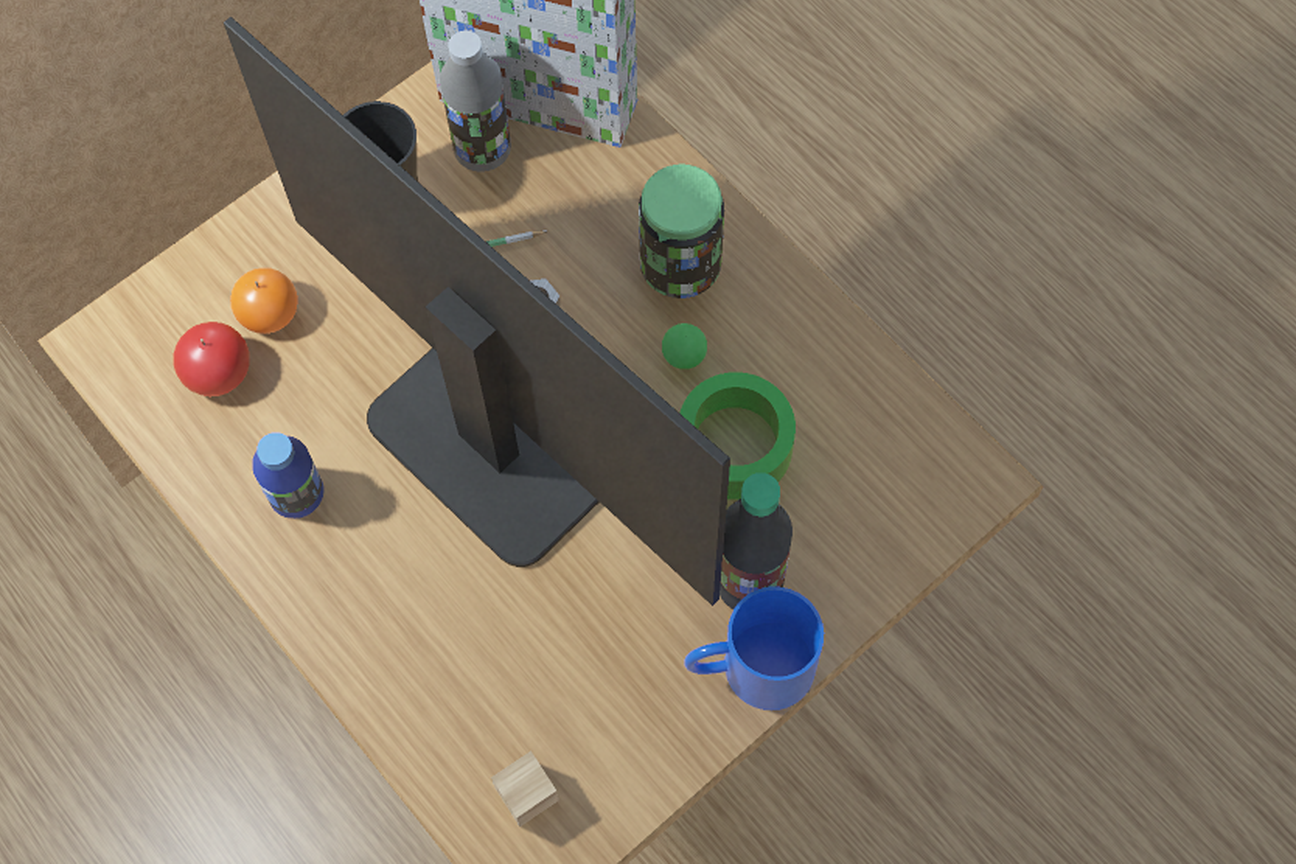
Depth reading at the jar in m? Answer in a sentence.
The camera is 1.7 m from the jar.
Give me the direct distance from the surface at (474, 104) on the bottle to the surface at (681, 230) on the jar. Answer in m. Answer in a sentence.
They're about 0.24 m apart.
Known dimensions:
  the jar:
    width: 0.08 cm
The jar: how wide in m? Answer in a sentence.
Roughly 0.08 m. The 0.08 cm figure must have the wrong number or unit.
